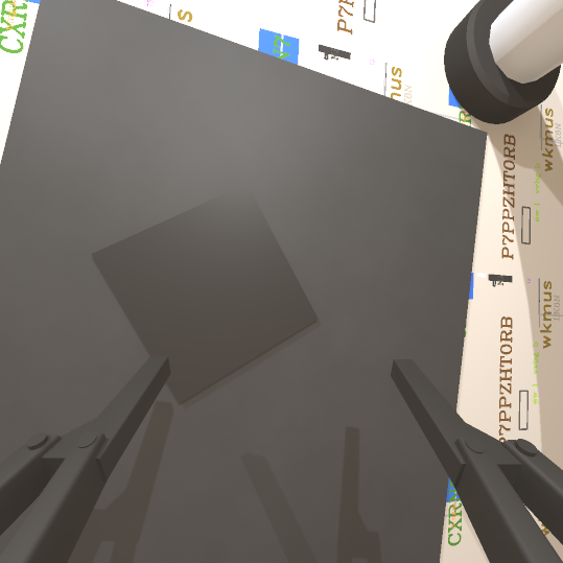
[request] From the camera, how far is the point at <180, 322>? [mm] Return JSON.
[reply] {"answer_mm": 153}
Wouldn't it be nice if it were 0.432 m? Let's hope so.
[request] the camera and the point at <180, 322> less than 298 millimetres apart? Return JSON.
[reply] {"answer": true}
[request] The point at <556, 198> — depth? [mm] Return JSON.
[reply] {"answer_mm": 229}
